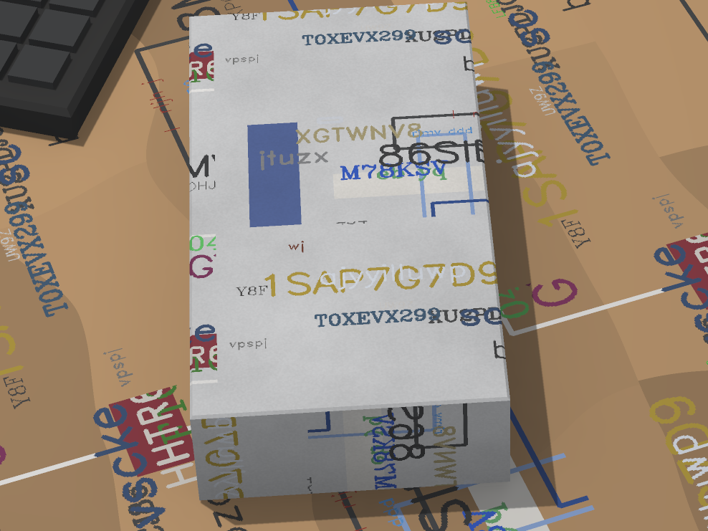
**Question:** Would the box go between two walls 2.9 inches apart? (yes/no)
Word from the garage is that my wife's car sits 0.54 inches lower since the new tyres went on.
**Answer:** No.

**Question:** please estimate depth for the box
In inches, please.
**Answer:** It's about 33.9 inches away.

